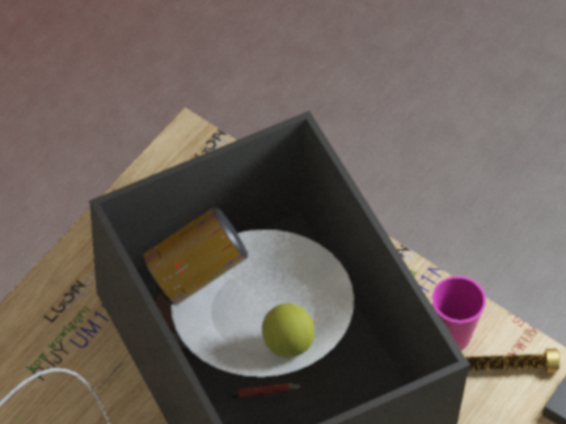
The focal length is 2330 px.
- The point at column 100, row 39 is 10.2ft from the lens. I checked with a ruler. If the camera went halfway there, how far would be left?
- 5.1ft.
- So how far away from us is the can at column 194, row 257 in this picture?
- 7.1ft.
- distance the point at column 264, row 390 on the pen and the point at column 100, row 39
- 3.1ft.
